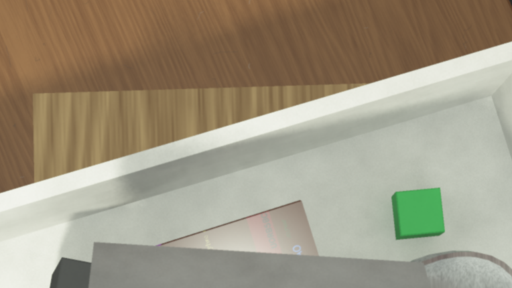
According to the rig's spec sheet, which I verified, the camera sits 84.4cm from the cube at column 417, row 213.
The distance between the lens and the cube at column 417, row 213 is 84.4cm.
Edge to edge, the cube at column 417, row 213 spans 3cm.
